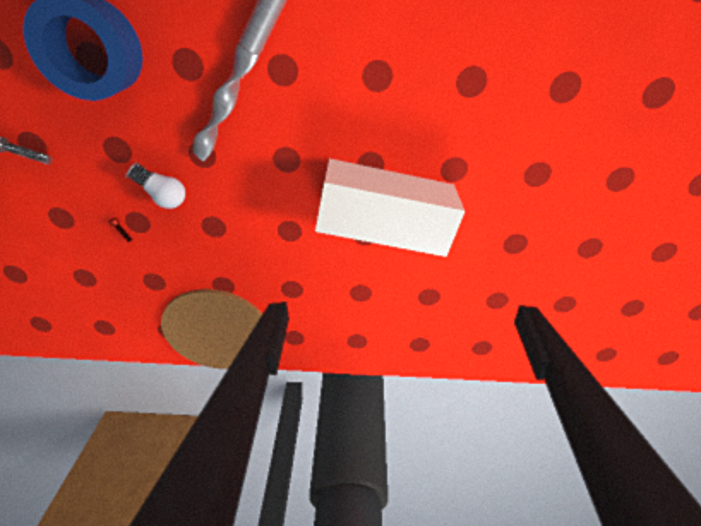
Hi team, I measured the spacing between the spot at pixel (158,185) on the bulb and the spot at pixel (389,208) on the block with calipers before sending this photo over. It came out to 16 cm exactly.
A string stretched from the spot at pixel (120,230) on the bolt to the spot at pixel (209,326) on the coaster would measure 11 cm.
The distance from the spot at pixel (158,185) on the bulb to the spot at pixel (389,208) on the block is 16 cm.
